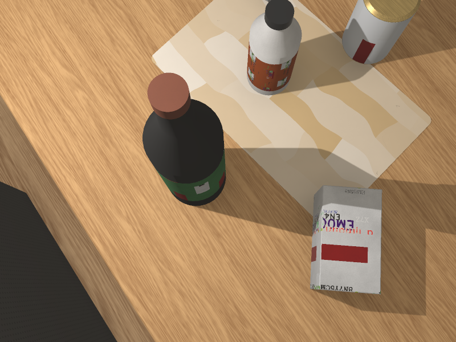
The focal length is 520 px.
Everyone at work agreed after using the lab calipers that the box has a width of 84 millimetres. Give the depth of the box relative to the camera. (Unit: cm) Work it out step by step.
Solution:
Real size = 8.4 cm (given)
Edge pixels: (312, 238), (381, 240)
Apparent size = sqrt((381 - 312)^2 + (240 - 238)^2) = 69 px
Depth = focal length * real size / apparent size = 520 * 8.4 / 69 = 63.3 cm
